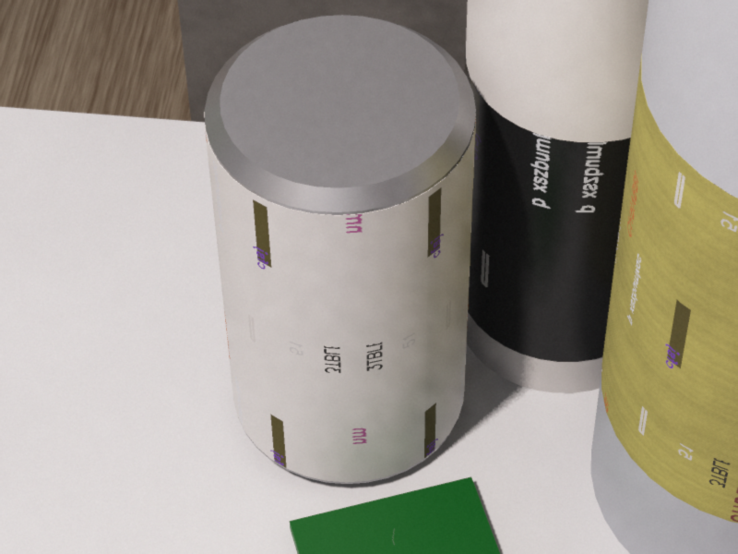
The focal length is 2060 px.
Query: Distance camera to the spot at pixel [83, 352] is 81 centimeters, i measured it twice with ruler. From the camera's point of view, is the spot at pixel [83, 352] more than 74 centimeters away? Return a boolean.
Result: True
